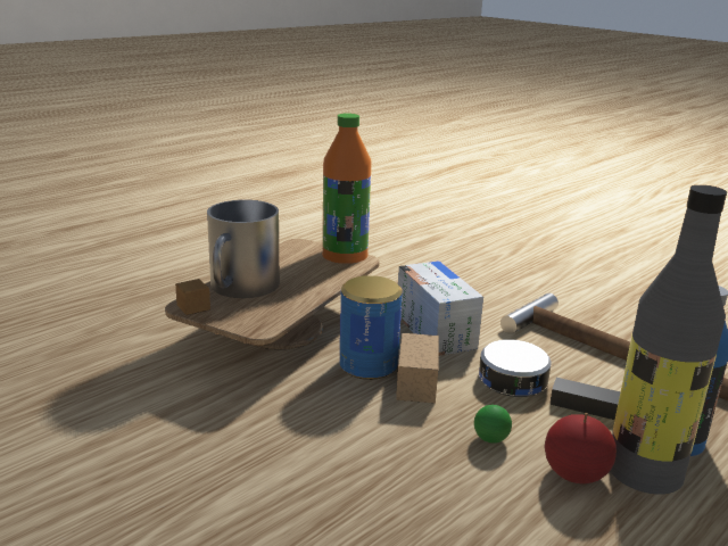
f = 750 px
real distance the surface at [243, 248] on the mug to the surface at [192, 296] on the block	8.5 cm
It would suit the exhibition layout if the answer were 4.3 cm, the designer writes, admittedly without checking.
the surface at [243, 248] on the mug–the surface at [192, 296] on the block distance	8.5 cm
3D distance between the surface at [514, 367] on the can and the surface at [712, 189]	32.1 cm
